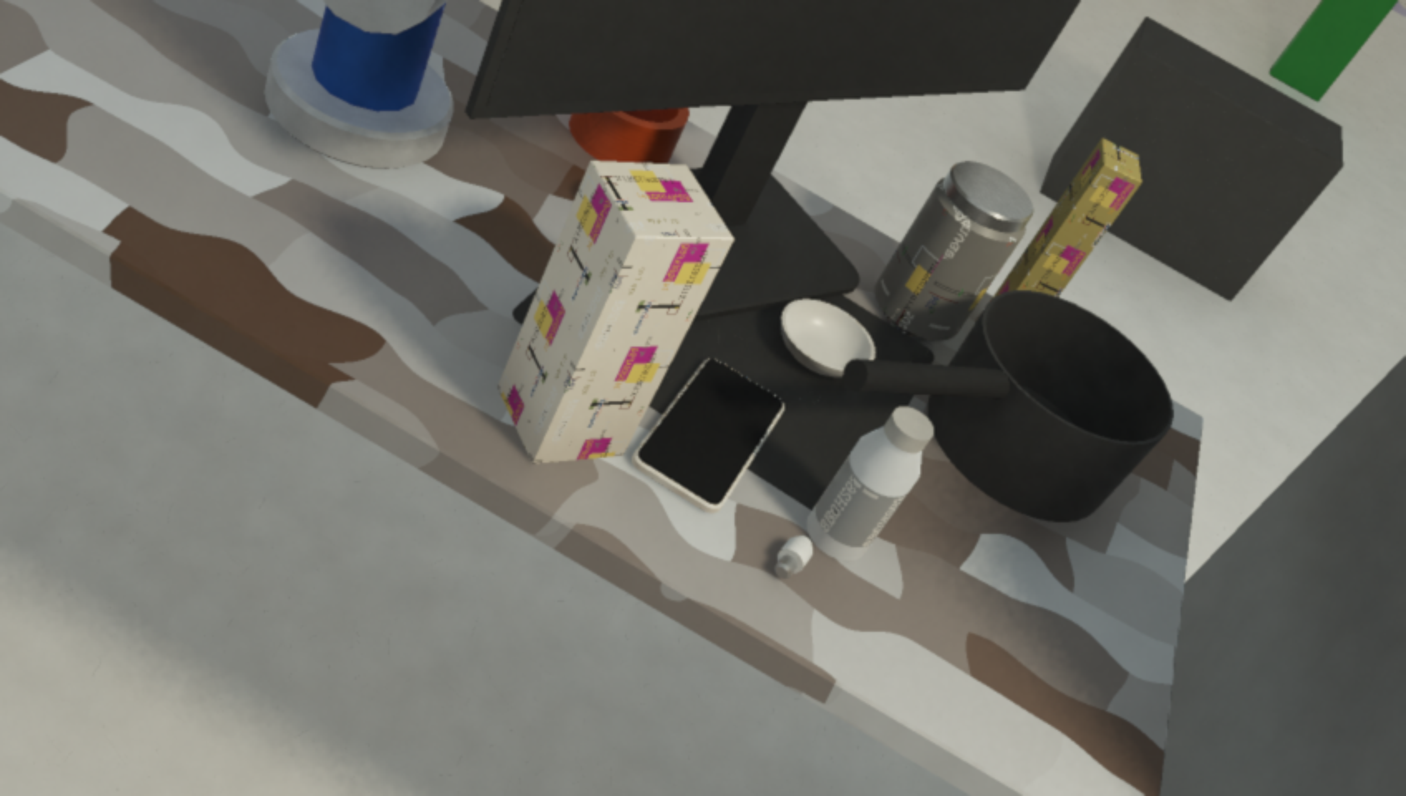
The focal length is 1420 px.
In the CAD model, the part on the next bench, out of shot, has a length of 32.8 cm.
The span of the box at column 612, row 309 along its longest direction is 21.4 cm.
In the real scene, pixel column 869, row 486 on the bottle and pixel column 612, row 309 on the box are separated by 21.8 cm, point to point.
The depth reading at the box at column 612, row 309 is 85.7 cm.
